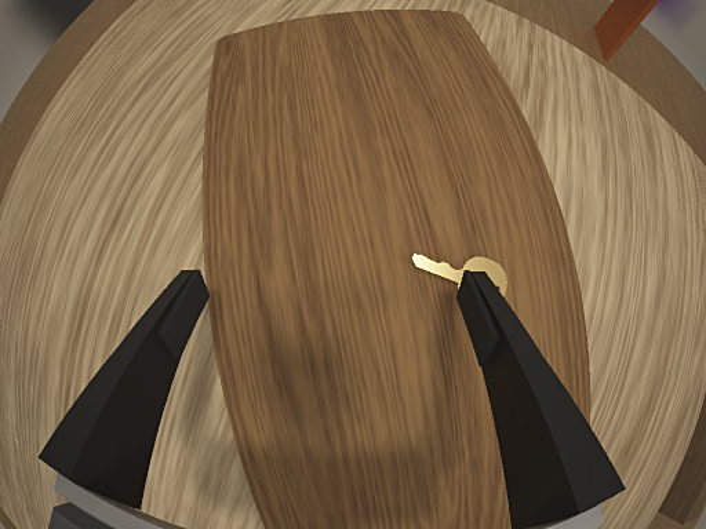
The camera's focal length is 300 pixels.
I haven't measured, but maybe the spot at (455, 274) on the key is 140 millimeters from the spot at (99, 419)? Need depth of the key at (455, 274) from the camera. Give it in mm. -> It's about 135 millimeters away.
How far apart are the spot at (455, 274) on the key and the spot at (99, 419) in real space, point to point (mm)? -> ~147 millimeters
